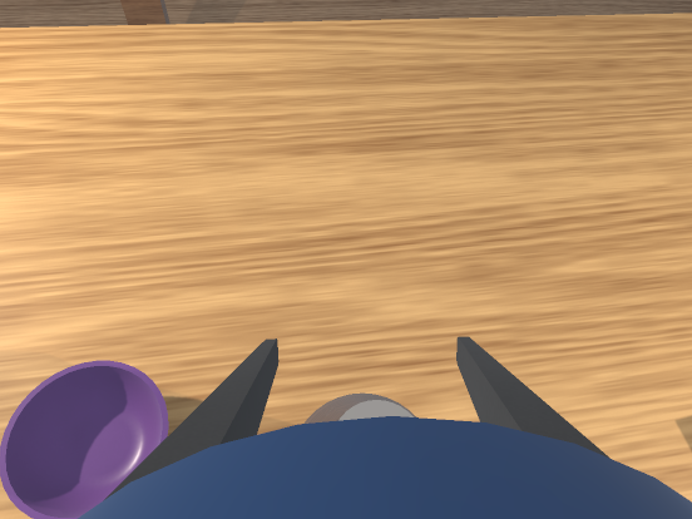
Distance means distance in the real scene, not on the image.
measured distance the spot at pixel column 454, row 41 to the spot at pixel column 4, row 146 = 379mm.
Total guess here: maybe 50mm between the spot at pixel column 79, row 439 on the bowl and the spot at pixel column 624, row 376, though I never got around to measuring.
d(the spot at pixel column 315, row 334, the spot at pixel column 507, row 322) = 125mm.
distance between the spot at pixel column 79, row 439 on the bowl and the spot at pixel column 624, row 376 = 320mm.
